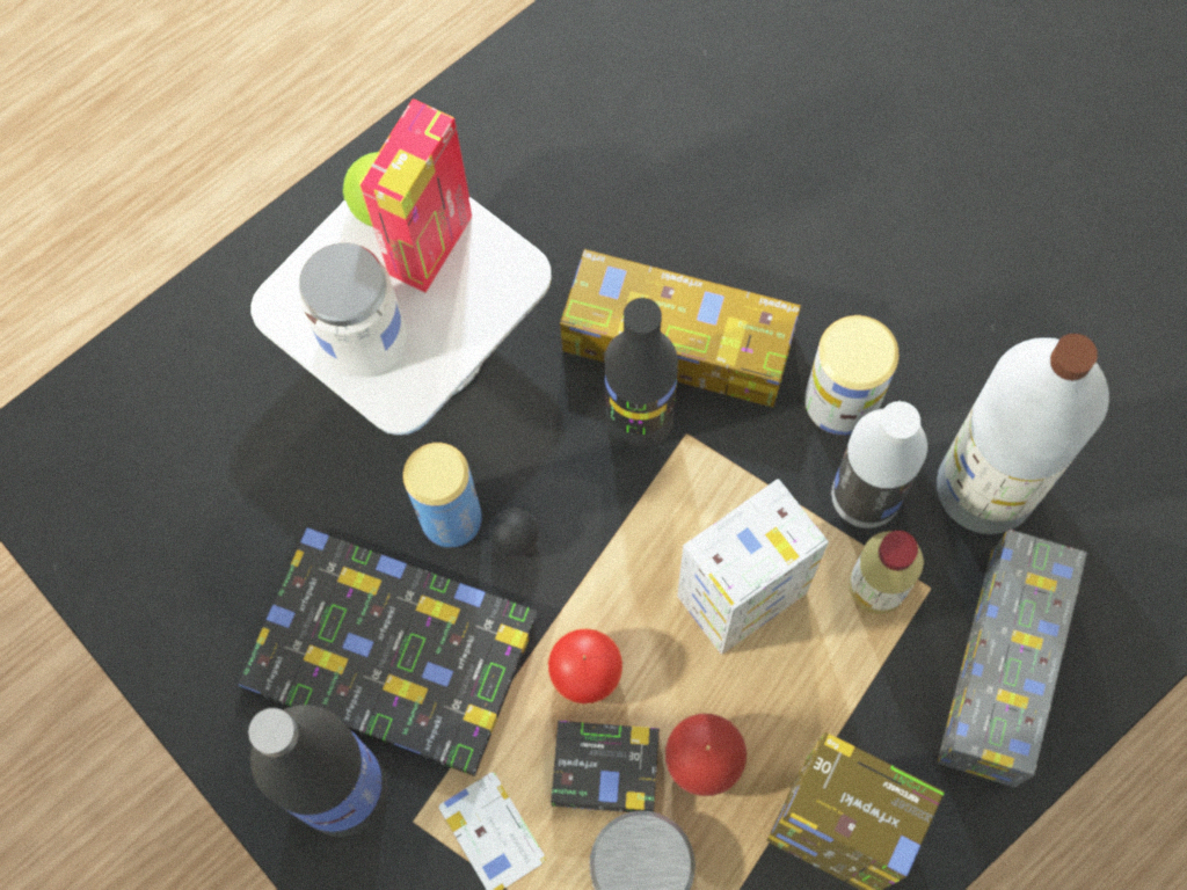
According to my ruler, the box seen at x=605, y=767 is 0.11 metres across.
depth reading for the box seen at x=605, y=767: 1.85 metres.
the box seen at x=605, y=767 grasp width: 0.11 metres.
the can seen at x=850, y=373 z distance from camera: 1.86 metres.
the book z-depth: 1.91 metres.
